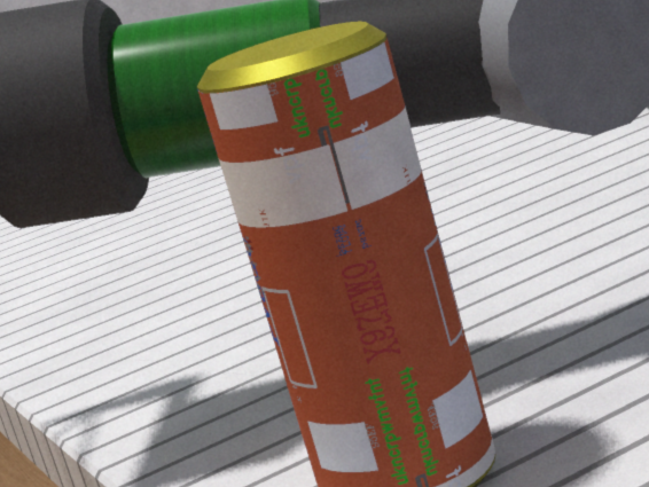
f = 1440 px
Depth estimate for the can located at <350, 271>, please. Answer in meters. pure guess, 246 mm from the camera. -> 0.379 m
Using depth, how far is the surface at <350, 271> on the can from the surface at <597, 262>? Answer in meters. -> 0.215 m
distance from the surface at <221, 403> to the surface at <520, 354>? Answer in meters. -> 0.113 m
